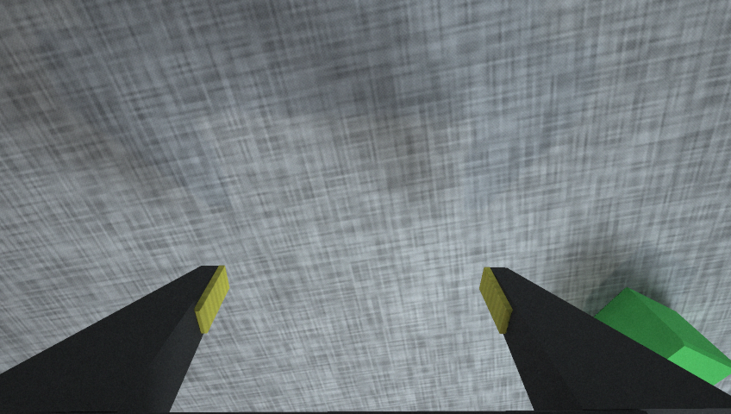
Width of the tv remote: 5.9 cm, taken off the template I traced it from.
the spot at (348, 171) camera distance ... 11 cm
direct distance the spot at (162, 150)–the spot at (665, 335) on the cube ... 17.3 cm
